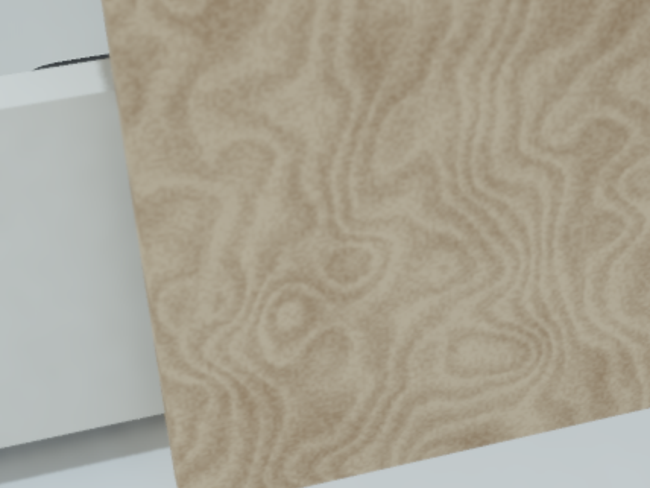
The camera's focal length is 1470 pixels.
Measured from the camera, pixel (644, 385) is 0.228 m away.
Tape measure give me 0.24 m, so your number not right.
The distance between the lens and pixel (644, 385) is 0.24 m.
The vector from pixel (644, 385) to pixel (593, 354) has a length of 0.013 m.
